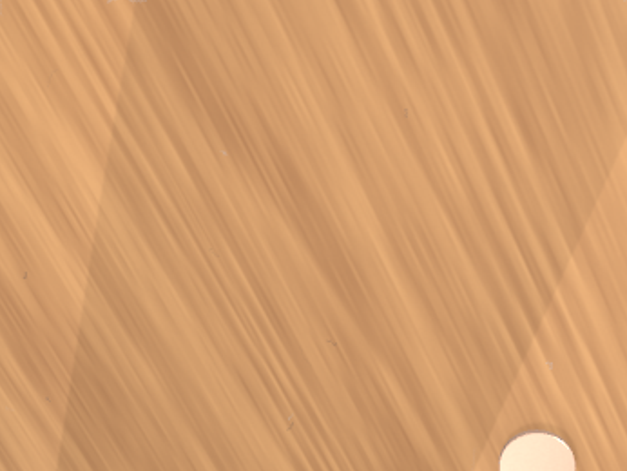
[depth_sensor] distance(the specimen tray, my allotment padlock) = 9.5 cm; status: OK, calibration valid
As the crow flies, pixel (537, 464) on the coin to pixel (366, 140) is 9 cm.
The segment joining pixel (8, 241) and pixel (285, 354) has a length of 7 cm.
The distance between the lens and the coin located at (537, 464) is 15 cm.
